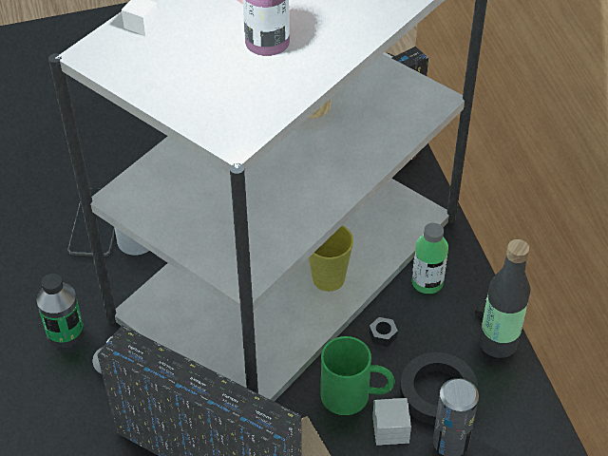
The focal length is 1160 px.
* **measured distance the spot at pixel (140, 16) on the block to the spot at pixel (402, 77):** 0.5 metres
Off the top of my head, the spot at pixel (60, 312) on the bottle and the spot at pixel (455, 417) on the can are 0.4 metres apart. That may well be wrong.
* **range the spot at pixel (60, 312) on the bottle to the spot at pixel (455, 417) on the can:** 0.6 metres
